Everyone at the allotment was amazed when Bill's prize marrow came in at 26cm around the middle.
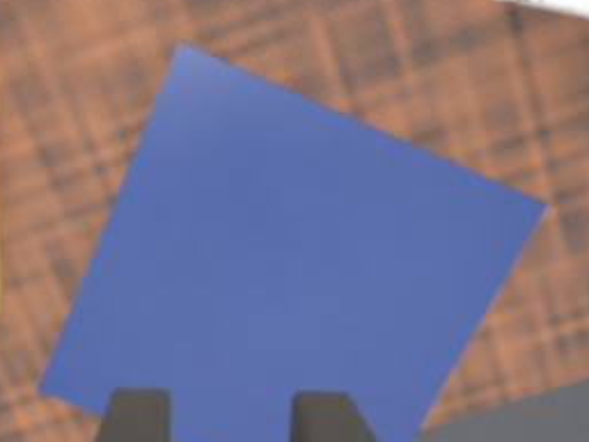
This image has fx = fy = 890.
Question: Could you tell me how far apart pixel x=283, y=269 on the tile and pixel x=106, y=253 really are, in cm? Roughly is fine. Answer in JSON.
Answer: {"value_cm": 4}

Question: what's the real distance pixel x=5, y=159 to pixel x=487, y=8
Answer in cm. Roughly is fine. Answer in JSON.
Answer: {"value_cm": 11}

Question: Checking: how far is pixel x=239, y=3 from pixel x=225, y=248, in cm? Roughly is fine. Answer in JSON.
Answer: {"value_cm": 5}

